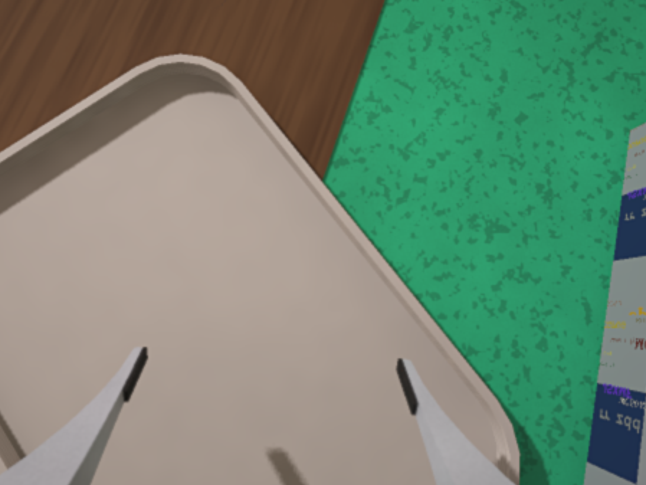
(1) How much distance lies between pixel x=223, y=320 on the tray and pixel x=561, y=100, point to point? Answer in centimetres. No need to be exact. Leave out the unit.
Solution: 17
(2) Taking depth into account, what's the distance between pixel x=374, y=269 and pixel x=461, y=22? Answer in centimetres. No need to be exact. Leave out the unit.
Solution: 12
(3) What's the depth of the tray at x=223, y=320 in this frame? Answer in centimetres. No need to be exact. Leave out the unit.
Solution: 16
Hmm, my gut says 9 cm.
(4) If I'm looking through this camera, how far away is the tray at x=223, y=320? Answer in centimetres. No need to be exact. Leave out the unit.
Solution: 16
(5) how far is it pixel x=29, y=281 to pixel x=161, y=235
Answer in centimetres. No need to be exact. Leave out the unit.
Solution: 5
